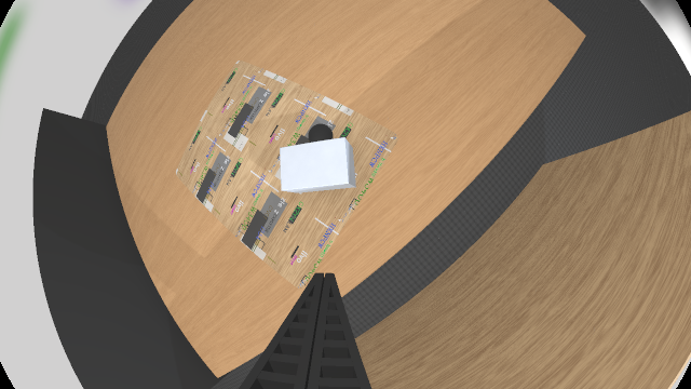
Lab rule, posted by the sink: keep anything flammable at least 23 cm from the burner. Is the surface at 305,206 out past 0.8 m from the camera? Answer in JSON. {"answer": false}
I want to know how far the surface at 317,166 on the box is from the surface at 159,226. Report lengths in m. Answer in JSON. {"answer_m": 0.512}
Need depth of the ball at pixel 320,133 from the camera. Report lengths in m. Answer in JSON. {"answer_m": 0.376}
